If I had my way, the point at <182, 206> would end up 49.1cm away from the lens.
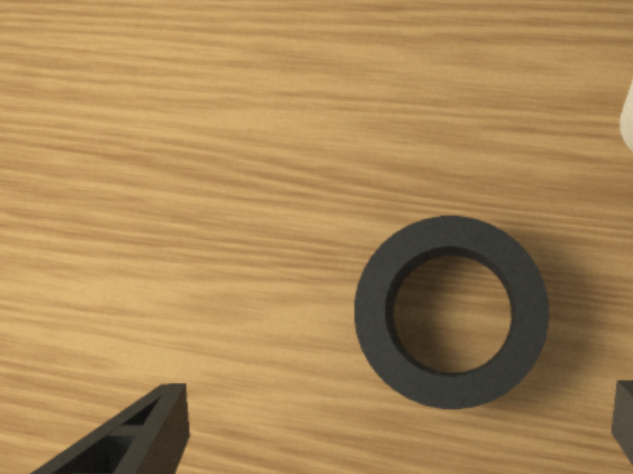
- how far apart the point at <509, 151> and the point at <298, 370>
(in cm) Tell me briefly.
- The vector from the point at <509, 151> to the point at <298, 370> has a length of 20.2cm.
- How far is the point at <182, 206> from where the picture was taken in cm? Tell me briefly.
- The point at <182, 206> is at a depth of 49cm.
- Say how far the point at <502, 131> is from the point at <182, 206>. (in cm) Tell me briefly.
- From the point at <502, 131> to the point at <182, 206> it is 22.8cm.
